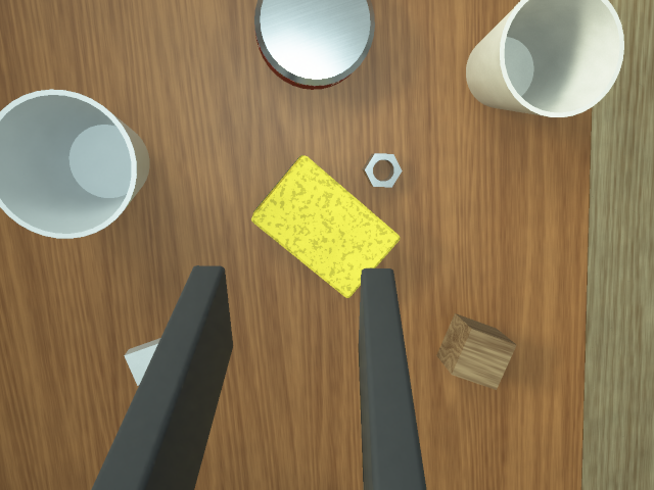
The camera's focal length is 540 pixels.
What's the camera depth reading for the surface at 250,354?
45.2 centimeters
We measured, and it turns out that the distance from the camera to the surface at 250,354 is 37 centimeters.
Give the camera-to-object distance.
37 centimeters
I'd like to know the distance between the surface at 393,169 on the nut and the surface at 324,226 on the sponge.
6.1 centimeters
